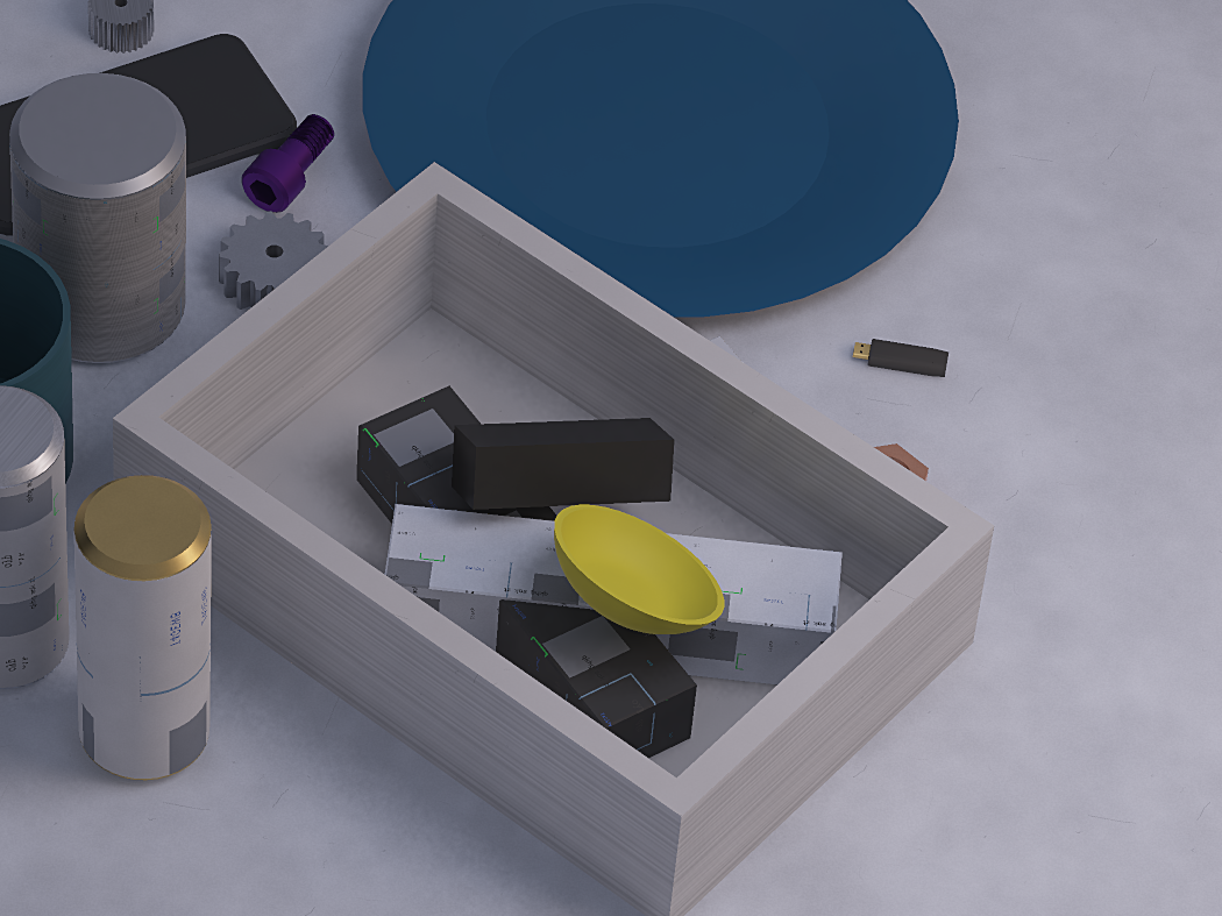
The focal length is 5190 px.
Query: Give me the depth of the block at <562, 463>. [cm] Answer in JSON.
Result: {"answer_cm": 212}
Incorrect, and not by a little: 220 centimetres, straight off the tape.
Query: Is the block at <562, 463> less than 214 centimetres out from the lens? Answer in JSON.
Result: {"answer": false}
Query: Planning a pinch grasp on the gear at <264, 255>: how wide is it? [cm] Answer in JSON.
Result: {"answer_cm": 5}
